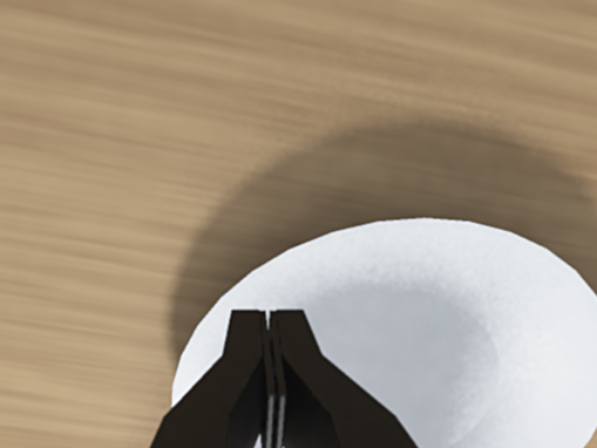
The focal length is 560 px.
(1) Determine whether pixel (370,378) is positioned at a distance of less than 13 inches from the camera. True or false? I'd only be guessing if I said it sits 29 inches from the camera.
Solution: true
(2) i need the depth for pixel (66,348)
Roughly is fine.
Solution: It's roughly 8 inches from the lens.
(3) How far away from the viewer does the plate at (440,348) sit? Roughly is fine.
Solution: I'd say 9 inches.
